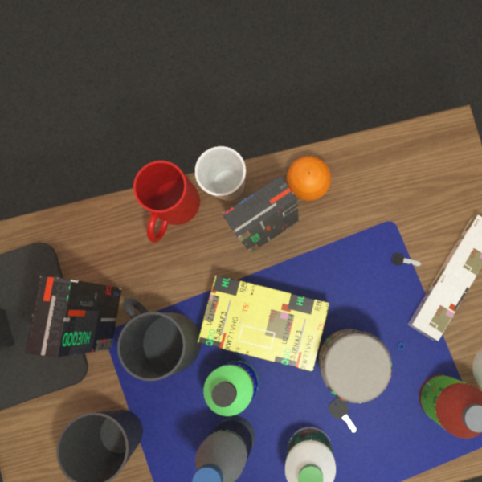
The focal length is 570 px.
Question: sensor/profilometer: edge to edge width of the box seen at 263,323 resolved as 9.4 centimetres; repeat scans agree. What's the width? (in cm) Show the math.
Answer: True size ≈ 9.4 cm (as stated)
So the width is 9.4 cm.
